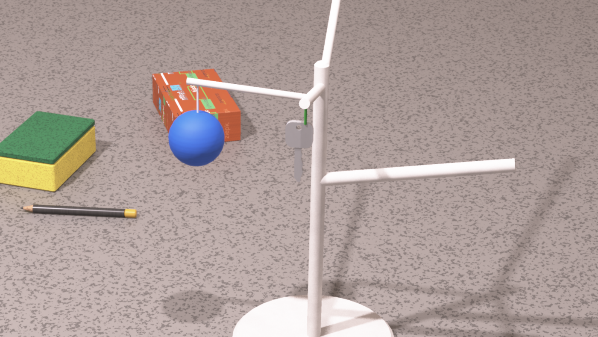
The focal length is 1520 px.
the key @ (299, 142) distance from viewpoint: 41.4 inches.
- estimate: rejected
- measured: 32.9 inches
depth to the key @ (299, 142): 32.9 inches.
